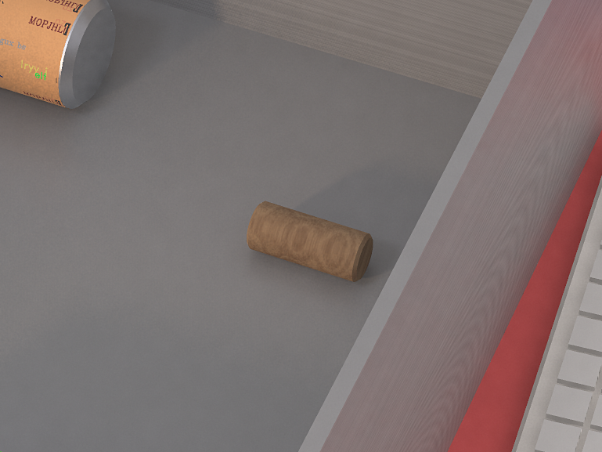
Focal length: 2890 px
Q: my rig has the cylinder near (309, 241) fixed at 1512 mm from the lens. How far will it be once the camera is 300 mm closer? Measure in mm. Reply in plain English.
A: That comes to 1212 mm.
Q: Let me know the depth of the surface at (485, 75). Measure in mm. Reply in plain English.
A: 1591 mm.
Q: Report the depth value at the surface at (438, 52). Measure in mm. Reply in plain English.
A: 1593 mm from the camera.
